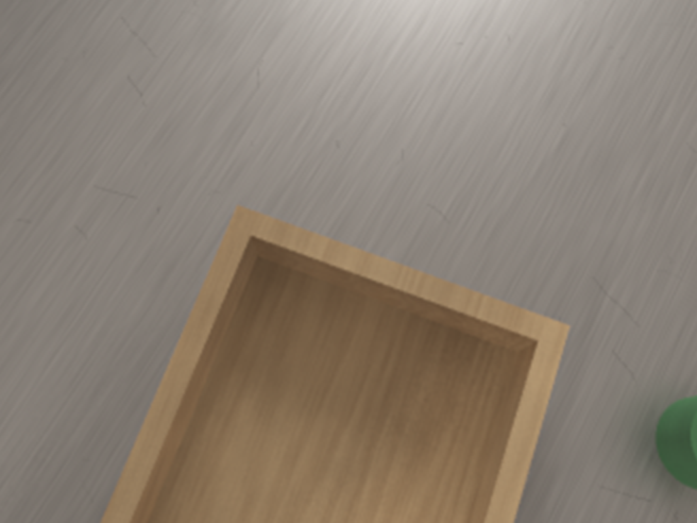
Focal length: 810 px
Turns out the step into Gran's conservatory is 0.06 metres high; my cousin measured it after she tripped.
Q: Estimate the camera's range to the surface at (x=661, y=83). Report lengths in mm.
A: 296
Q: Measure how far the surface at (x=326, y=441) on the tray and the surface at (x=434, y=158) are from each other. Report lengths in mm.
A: 103
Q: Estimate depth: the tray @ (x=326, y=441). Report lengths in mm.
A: 261
